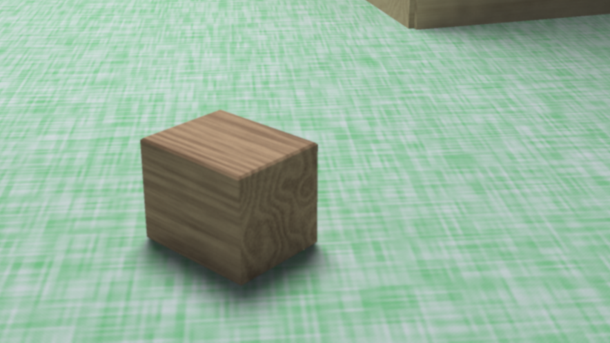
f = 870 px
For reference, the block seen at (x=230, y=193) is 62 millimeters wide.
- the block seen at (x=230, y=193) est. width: 62 millimeters.
